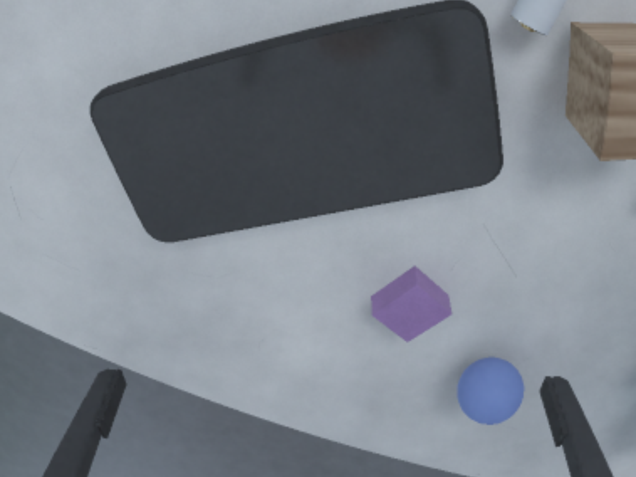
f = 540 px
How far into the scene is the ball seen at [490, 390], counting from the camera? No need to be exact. 24 cm
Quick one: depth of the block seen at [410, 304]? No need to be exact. 23 cm
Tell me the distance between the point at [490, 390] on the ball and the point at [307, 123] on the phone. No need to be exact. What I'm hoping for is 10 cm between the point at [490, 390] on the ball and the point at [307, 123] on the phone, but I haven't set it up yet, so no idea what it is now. 15 cm
